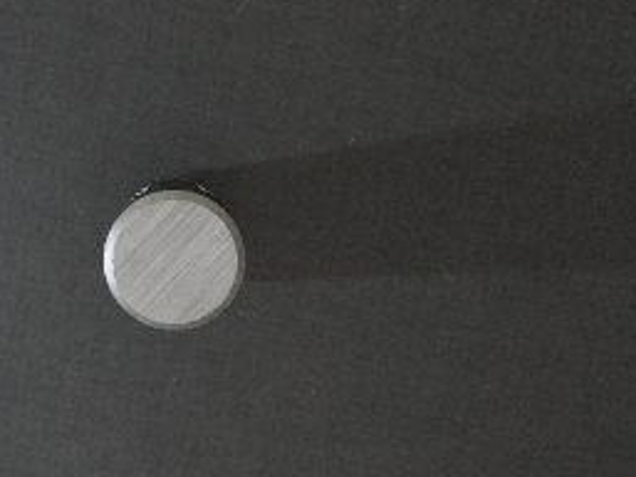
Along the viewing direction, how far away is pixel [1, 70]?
18.2 inches.
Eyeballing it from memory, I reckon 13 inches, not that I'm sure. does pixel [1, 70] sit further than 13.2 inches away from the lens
Yep.
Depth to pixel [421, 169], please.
20.2 inches.
